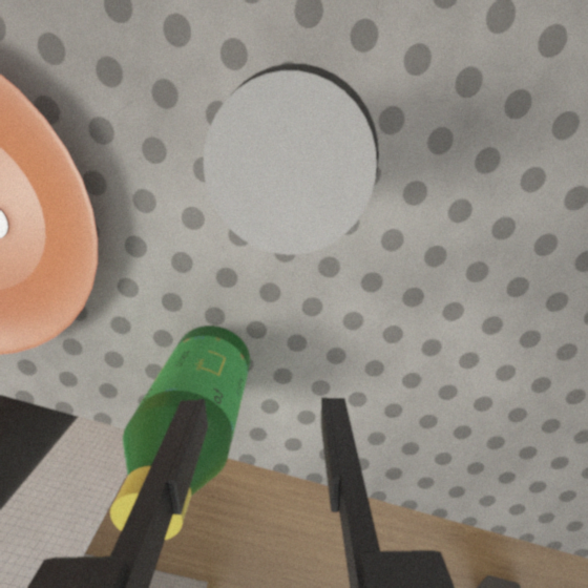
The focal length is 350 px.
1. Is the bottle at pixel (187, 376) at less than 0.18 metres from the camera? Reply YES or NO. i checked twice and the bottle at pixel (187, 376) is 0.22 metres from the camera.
NO
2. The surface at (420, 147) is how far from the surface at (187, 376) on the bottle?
~0.21 metres
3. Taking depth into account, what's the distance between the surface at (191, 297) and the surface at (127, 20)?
~0.18 metres
